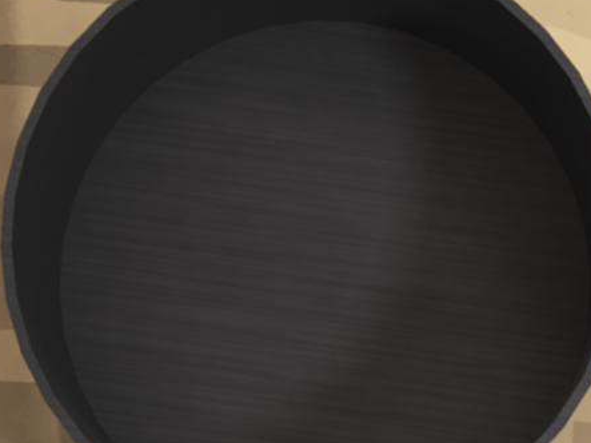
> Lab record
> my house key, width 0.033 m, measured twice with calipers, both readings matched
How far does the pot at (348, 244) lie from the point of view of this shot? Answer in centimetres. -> 93.4
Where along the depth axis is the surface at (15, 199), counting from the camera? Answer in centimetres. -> 84.9
